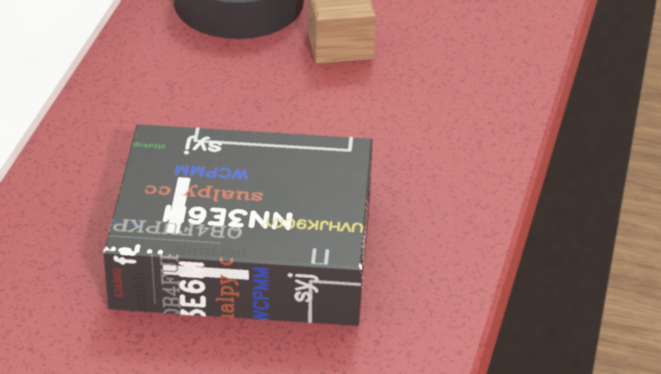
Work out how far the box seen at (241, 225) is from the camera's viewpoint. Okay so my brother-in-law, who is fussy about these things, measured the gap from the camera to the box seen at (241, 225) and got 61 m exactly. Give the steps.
61 m can't be right, so I'll go by the picture.
Real size ≈ 9.0 cm
Edge pixels: (113, 215), (366, 232)
Apparent size = √((366 − 113)² + (232 − 215)²) = 254 px
Focal length ≈ 1740 px
Distance = focal length × real size ÷ apparent size = 1740 × 9.0 ÷ 254 = 61.7 cm
